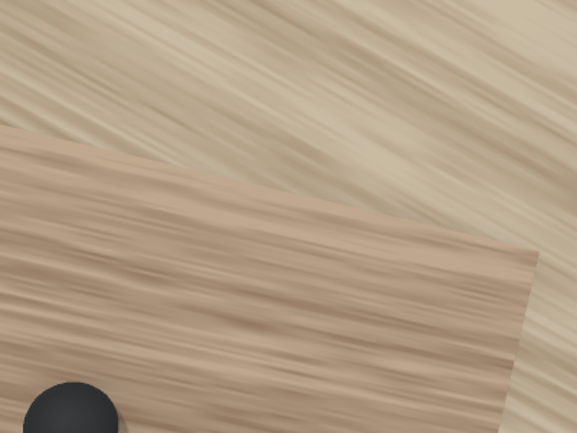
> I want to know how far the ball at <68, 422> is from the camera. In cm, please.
~40.6 cm.
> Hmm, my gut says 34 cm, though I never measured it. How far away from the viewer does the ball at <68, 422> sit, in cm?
~40.6 cm.
